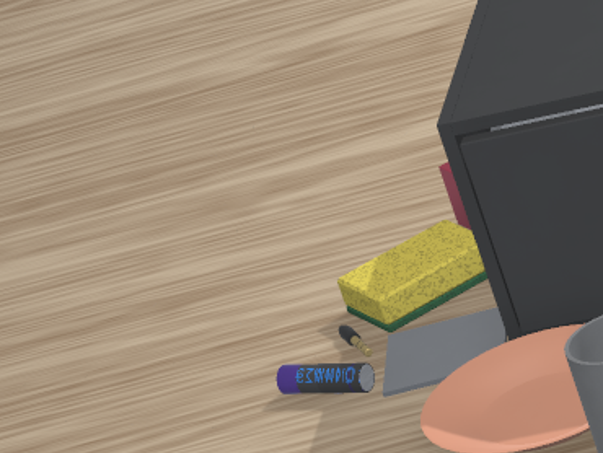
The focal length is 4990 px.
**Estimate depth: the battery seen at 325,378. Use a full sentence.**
The battery seen at 325,378 is at a depth of 3.5 m.

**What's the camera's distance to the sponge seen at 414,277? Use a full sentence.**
The range from the camera to the sponge seen at 414,277 is 3.57 m.

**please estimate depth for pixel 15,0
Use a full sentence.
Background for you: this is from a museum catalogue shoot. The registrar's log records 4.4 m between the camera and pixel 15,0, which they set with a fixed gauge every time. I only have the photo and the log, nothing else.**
Pixel 15,0 sits 4.4 m from the camera.

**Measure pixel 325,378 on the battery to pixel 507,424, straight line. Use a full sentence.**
The direct distance between pixel 325,378 on the battery and pixel 507,424 works out to 0.18 m.

